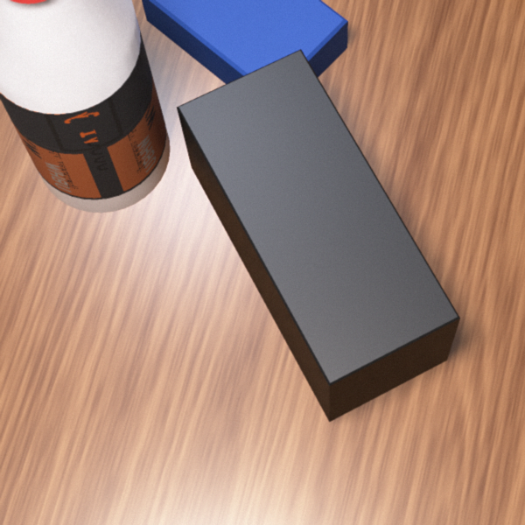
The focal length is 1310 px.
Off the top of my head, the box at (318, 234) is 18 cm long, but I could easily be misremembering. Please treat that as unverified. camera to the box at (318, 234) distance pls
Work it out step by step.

True span ≈ 14.1 cm
Edges: (236, 78), (402, 383)
Span in pixels = √((402 - 236)² + (383 - 78)²) = 347 px
Depth = focal length × true span / span in pixels = 1310 × 14.1 / 347 = 53.2 cm
